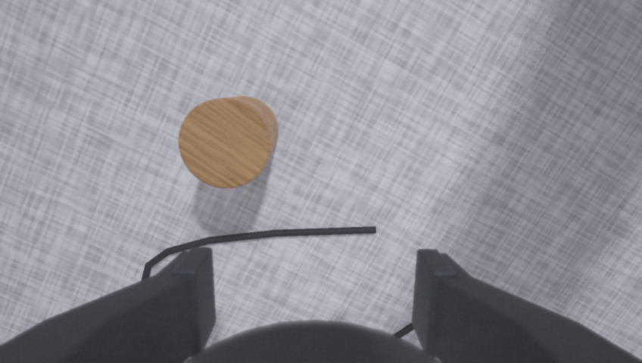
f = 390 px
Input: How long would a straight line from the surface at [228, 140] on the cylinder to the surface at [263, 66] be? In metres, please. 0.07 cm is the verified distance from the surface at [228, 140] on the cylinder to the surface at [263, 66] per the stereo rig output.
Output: Roughly 0.07m. The 0.07 cm figure must have the wrong number or unit.
